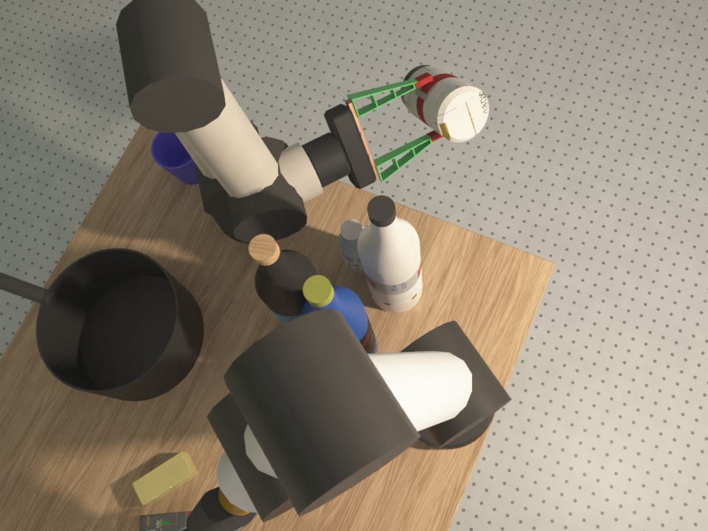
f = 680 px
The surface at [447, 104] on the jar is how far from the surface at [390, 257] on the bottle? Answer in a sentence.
It's about 21.5 centimeters.

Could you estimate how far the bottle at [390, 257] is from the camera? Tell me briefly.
Roughly 79.3 centimeters from the viewpoint.

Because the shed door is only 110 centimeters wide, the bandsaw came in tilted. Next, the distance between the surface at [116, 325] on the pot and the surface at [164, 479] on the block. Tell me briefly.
About 24.7 centimeters apart.

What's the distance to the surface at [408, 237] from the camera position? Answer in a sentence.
The depth is 79.7 centimeters.

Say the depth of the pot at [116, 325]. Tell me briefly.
103.1 centimeters or so.

